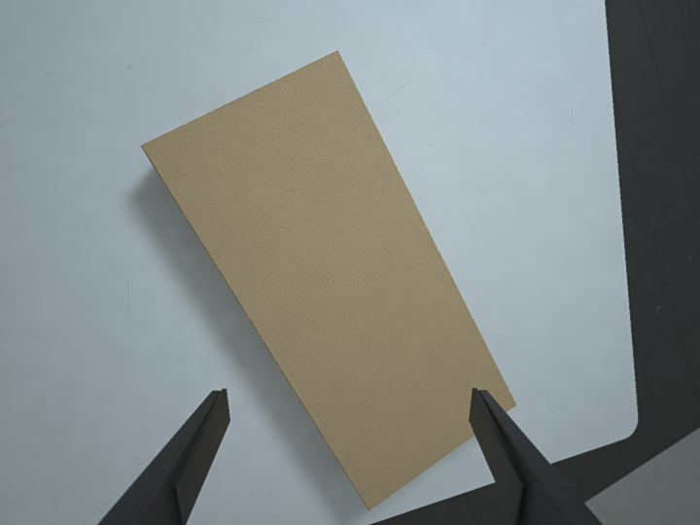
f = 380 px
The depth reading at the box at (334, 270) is 9 inches.
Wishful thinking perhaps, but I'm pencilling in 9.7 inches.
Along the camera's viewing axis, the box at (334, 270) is 9 inches out.
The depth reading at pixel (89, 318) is 9.2 inches.
